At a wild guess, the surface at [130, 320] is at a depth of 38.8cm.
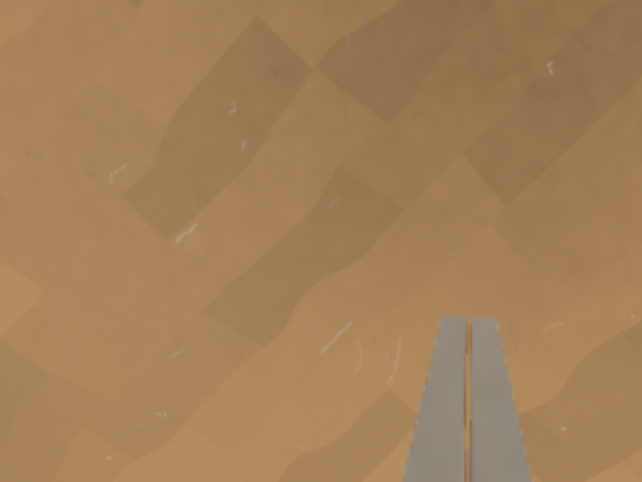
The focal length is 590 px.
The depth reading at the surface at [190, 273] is 22.7cm.
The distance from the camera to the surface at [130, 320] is 24.2cm.
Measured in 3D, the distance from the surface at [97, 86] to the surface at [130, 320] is 8.8cm.
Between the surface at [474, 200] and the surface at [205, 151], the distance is 8.8cm.
